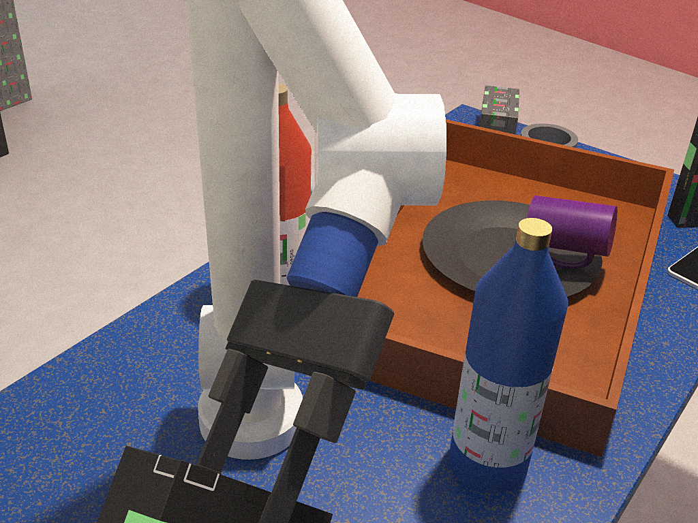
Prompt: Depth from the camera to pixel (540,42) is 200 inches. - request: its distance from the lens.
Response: 200 inches.

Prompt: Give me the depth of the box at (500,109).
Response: 70 inches.

